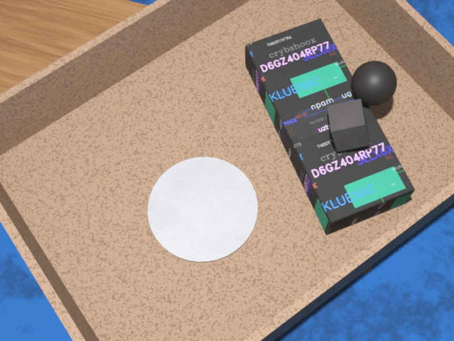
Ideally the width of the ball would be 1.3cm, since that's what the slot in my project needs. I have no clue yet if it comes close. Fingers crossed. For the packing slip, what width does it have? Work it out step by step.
Depth ≈ 54.3 cm
Edges: (351, 81), (396, 85)
Span in pixels = √((396 − 351)² + (85 − 81)²) = 45 px
Focal length ≈ 620 px
True span = depth × span in pixels / focal length = 54.3 × 45 / 620 = 3.9 cm
